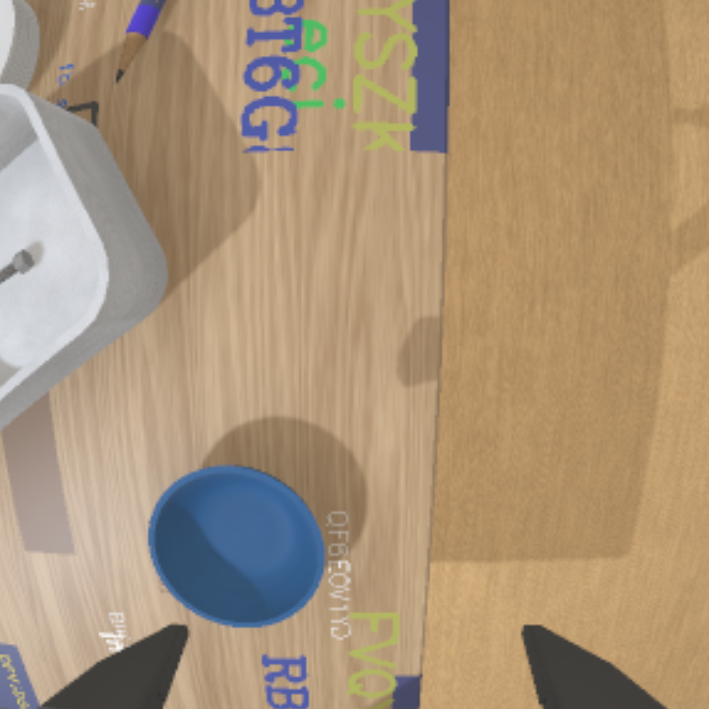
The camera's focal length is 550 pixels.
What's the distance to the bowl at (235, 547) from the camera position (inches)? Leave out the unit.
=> 9.6
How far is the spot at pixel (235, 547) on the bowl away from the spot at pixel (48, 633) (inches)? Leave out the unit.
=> 5.7
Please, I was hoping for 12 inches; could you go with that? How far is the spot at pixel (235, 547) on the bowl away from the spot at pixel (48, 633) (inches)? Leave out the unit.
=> 5.7
